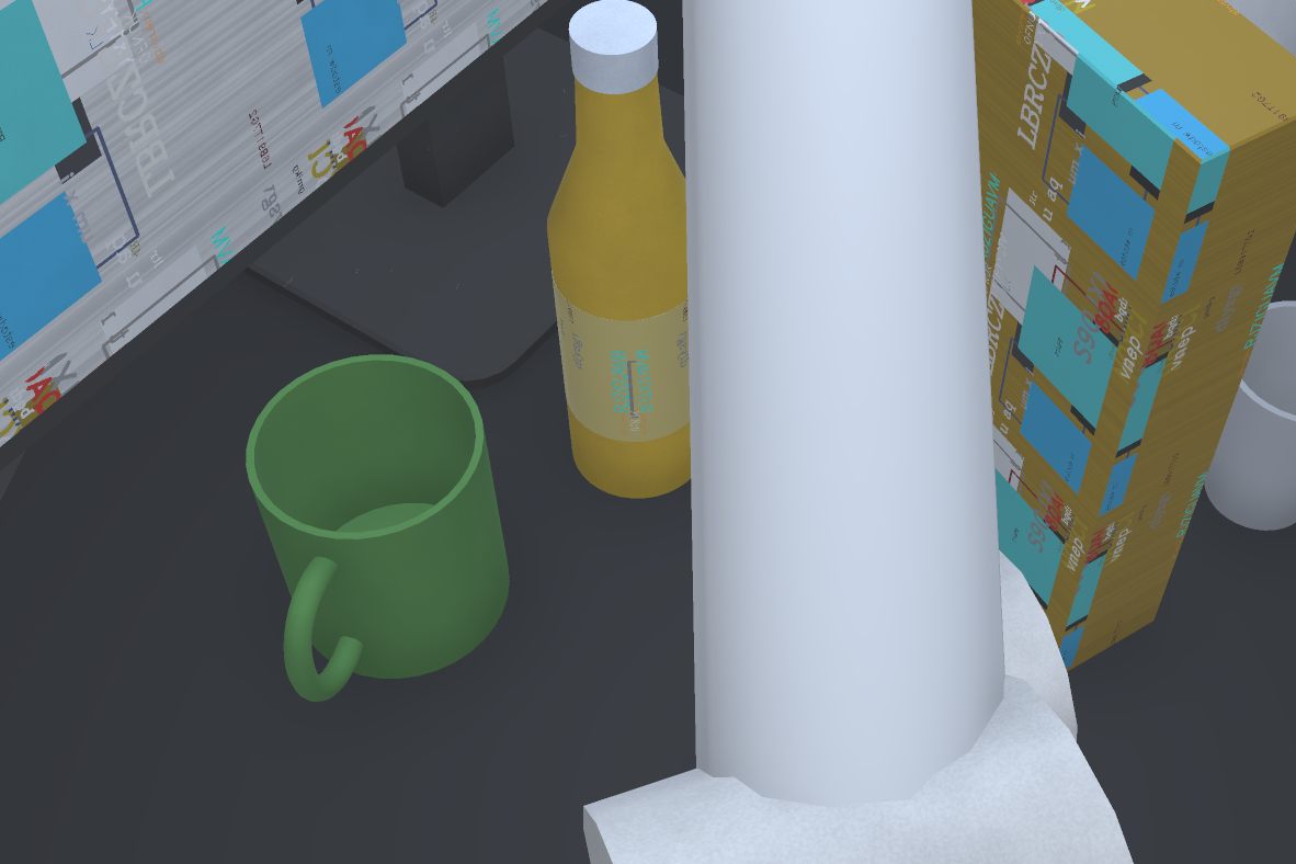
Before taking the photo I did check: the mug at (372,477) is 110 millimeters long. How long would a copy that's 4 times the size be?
440 millimeters
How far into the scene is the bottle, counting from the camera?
541 millimeters
